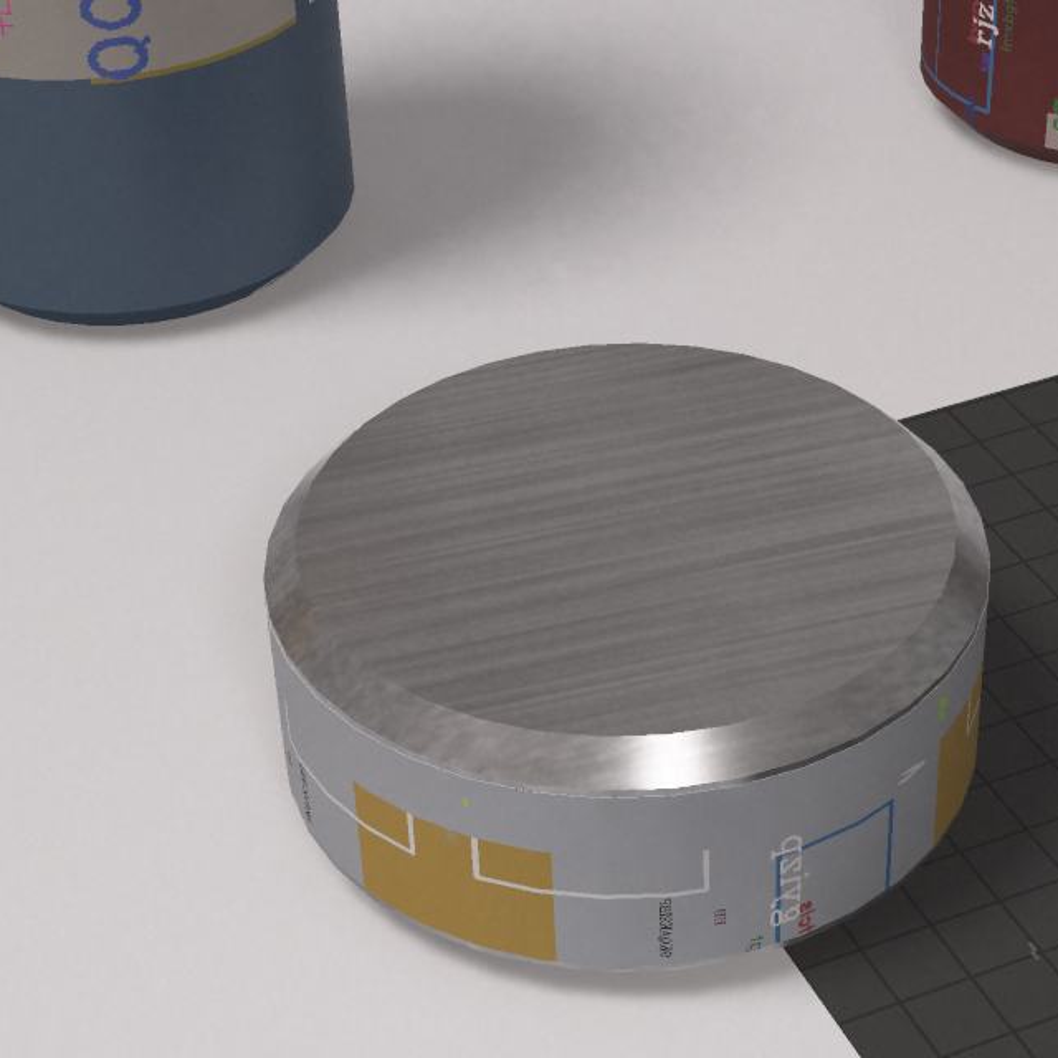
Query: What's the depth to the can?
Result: 0.294 metres.
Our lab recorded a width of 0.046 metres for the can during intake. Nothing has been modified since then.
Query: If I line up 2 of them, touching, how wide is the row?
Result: 0.092 metres.
